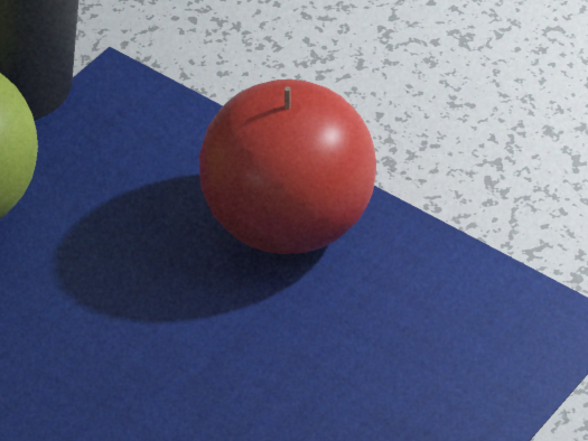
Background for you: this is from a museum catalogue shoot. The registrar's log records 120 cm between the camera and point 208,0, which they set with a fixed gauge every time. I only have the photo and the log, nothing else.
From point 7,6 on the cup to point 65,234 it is 10.3 cm.
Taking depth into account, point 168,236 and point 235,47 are 12.7 cm apart.
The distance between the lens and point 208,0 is 120 cm.
